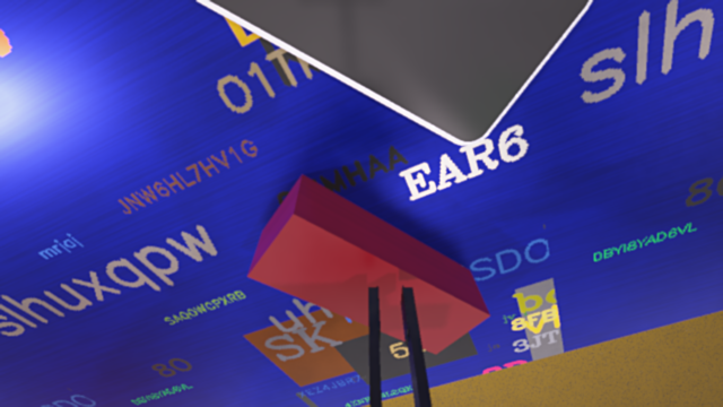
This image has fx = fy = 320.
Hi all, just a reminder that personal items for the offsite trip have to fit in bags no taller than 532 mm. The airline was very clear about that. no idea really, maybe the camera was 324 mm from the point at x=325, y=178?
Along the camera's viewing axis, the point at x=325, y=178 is 150 mm out.
